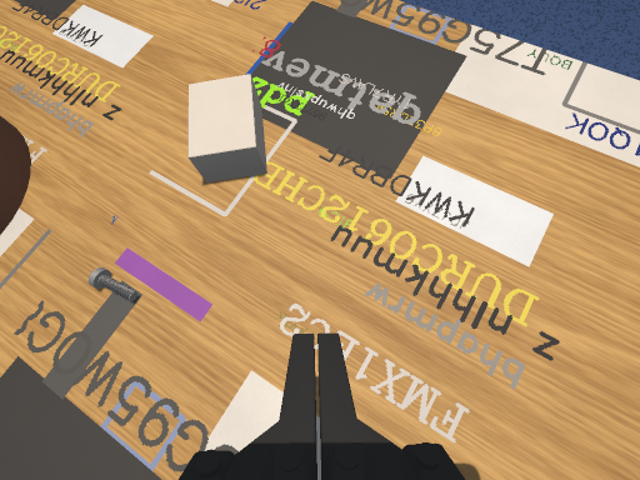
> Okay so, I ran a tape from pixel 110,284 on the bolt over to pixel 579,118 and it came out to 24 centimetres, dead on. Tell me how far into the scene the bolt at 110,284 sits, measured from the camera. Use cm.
approximately 17.3 centimetres
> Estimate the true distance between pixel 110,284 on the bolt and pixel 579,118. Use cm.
24 centimetres
